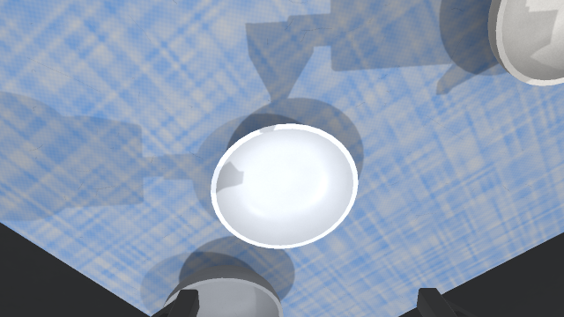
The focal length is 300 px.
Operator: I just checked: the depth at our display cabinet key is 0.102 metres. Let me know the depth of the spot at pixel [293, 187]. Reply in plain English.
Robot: That's 0.204 metres.
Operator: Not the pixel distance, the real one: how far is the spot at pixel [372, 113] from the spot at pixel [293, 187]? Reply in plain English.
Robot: About 0.07 metres.
